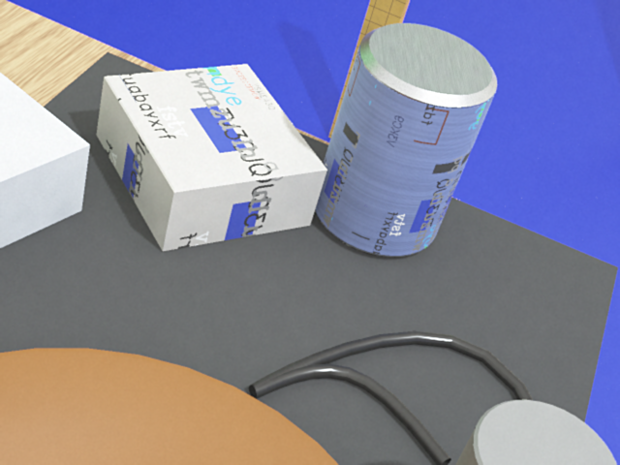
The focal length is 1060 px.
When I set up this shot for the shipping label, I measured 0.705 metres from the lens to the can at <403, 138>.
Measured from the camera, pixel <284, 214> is 0.762 metres away.
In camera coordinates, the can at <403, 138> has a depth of 0.705 metres.
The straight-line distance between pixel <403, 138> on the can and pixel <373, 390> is 0.168 metres.
